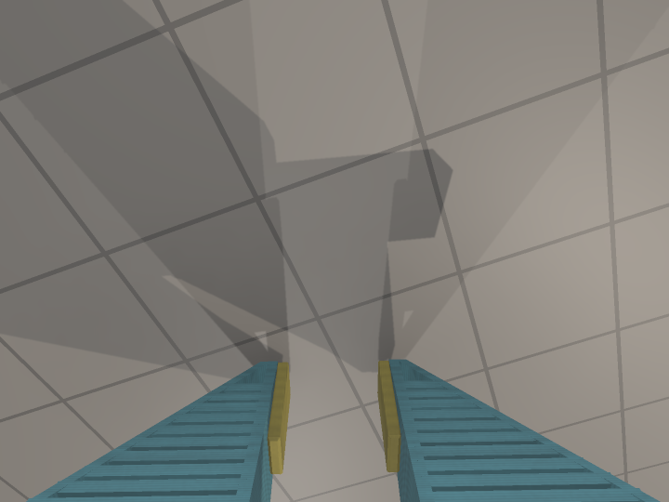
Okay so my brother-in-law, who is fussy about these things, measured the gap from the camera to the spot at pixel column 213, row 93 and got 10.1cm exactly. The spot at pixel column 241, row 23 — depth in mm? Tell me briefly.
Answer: The depth is 94 mm.
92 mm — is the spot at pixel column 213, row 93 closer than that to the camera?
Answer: no
